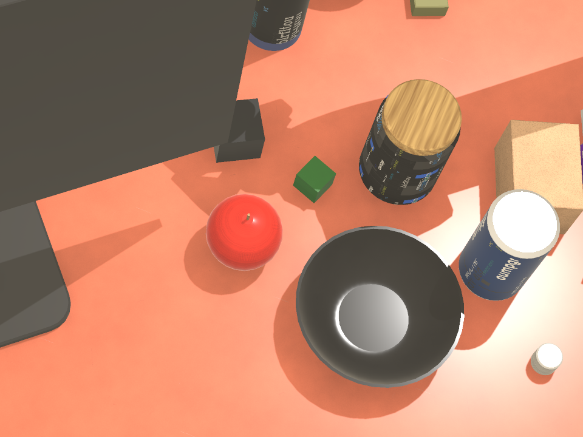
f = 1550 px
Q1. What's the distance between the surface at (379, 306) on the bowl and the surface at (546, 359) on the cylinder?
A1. Approx. 16.1cm.

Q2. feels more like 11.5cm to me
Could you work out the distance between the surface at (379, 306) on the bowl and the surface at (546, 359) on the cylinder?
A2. Approx. 16.1cm.

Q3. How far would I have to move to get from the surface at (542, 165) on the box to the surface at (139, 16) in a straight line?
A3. Approx. 50.4cm.

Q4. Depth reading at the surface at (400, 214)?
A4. Approx. 149.2cm.

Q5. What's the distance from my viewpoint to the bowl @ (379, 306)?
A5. Approx. 145cm.

